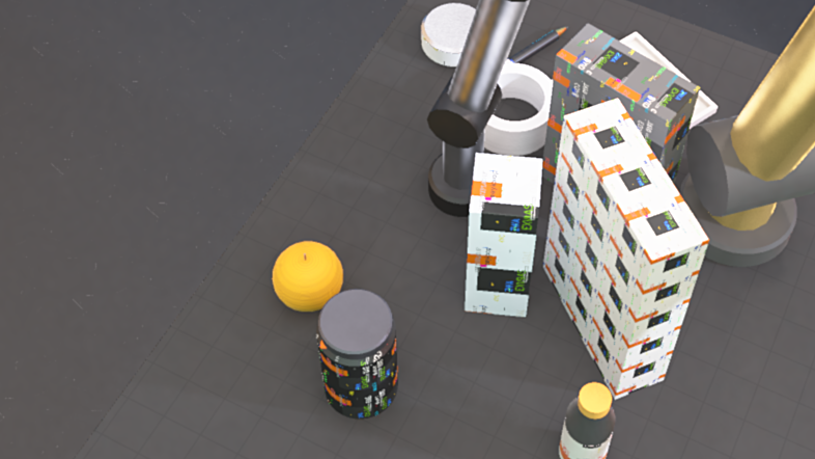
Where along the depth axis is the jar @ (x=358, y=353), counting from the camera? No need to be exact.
~1.16 meters.

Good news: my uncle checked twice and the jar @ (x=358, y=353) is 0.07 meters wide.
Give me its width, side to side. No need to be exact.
0.07 meters.

